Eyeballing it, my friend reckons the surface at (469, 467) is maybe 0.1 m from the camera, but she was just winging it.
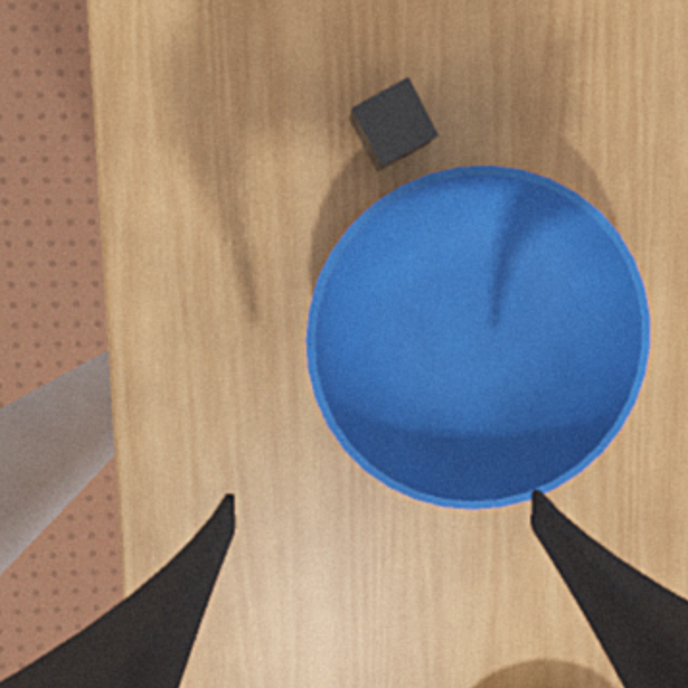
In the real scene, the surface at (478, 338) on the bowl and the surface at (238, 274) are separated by 0.094 m, point to point.
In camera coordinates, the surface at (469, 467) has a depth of 0.219 m.
